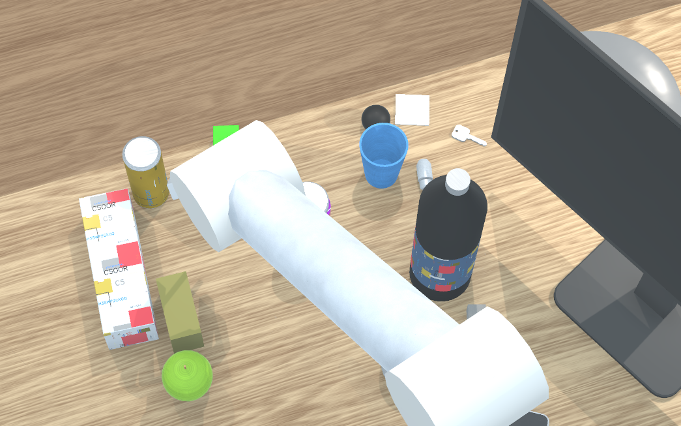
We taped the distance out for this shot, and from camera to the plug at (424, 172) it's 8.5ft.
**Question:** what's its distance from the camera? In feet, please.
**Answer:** 8.5

